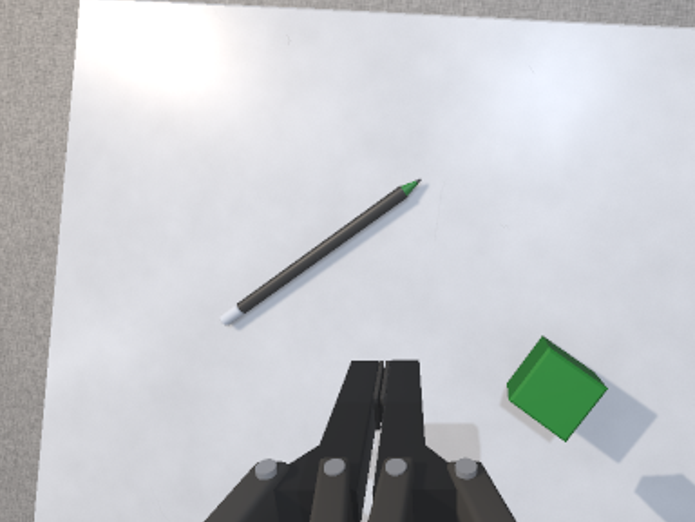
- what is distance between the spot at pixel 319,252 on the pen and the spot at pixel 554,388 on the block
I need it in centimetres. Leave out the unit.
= 14.6
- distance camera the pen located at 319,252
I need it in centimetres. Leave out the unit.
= 27.1
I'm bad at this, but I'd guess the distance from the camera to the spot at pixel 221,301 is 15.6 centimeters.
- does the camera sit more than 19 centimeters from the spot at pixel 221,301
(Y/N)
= Y
